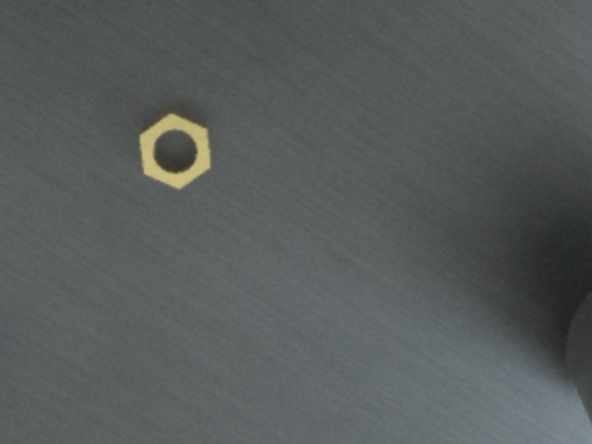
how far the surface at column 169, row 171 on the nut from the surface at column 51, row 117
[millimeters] It's about 39 millimeters.
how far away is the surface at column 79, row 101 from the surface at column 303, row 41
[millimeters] My estimate is 67 millimeters.
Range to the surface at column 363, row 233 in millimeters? 322 millimeters.
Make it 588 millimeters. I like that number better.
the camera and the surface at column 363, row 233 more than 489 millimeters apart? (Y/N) N
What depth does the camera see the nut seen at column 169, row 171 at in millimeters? Approximately 304 millimeters.
